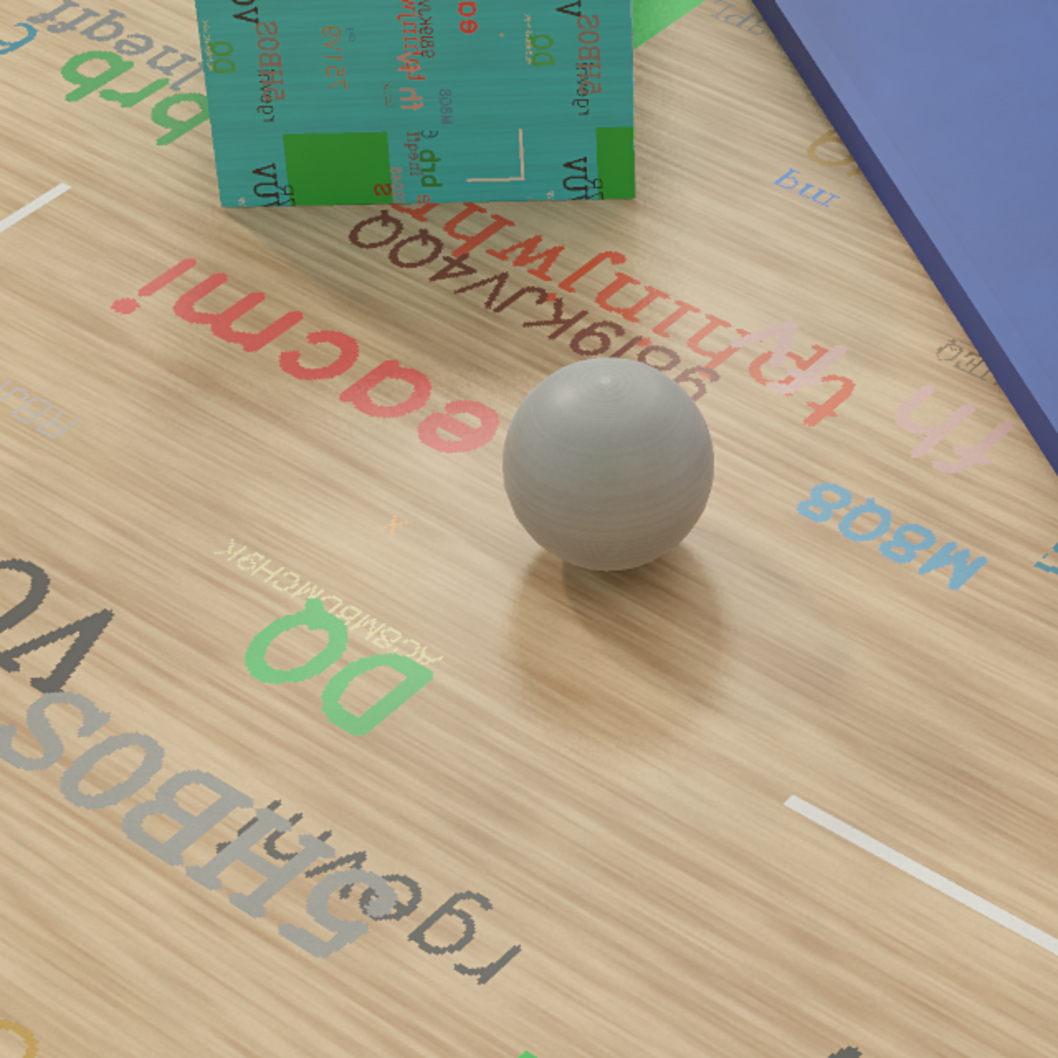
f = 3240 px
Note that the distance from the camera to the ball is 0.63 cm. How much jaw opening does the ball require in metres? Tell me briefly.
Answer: I'd estimate 0.042 metres.
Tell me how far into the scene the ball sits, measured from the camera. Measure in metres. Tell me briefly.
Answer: 0.63 cm can't be right. It looks like about 0.63 metres.
